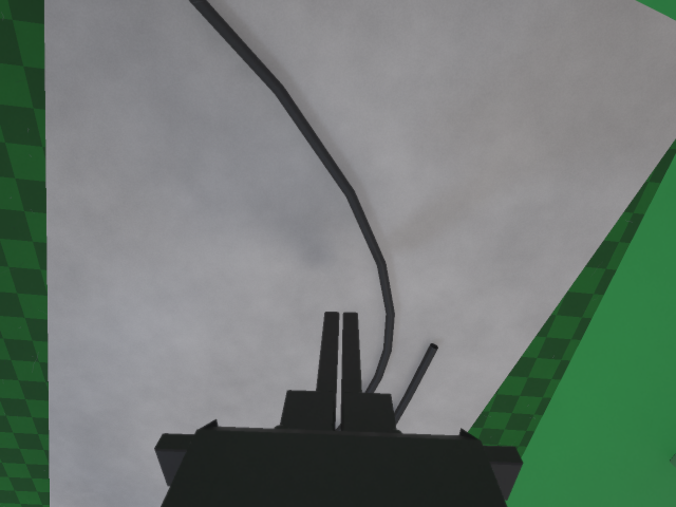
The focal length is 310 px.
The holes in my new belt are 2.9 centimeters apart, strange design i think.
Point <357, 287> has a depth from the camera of 21.4 centimeters.
